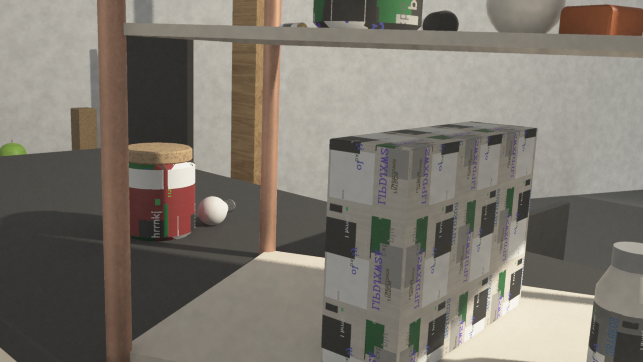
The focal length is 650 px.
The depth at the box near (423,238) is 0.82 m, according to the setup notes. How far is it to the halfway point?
0.41 m

